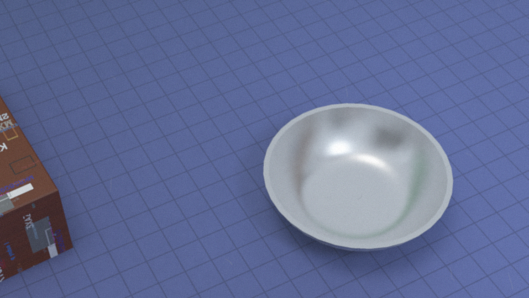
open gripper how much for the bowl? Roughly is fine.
4 inches.
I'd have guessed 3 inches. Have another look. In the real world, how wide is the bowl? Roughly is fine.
4 inches.
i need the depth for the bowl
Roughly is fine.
20 inches.
